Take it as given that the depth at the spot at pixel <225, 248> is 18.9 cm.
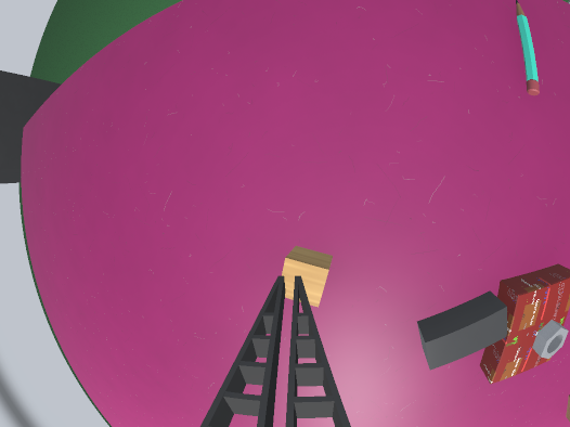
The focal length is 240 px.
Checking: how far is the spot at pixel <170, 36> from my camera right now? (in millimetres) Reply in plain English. Depth: 181 mm.
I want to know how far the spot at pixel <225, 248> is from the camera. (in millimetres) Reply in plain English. The depth is 189 mm.
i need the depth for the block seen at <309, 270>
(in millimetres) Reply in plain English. That's 143 mm.
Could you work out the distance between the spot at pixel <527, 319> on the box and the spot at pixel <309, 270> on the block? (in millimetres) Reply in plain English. 174 mm
